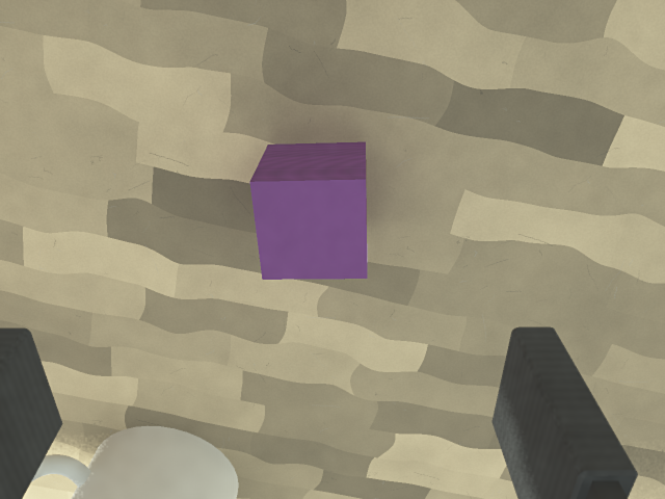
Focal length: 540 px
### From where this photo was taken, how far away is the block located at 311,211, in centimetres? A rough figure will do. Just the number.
20

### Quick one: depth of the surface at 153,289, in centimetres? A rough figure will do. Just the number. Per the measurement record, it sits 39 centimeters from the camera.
39

